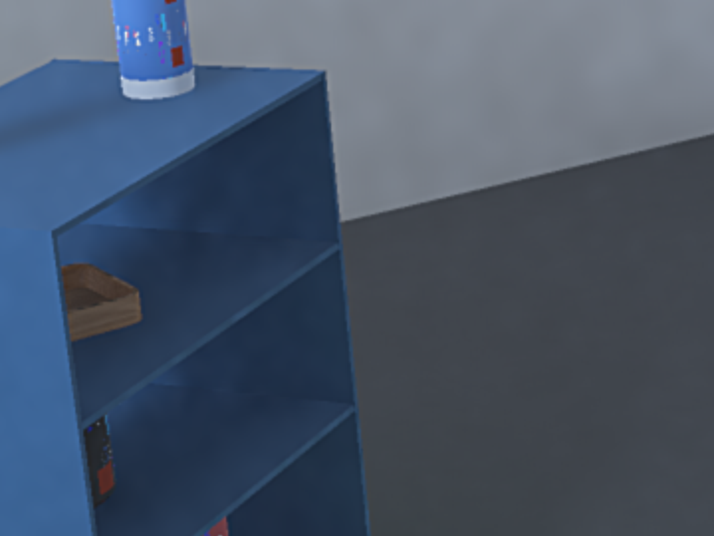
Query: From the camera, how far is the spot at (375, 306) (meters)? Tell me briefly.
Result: Estimated at 5.67 meters.
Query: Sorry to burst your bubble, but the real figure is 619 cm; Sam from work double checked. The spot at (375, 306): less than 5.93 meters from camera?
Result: no
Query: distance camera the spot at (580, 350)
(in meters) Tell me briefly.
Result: The camera is 5.82 meters from the spot at (580, 350).
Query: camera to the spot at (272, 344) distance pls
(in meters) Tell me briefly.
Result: 2.6 meters from the camera.
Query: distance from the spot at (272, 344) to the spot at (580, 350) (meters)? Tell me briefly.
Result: Straight line: 3.27 meters.
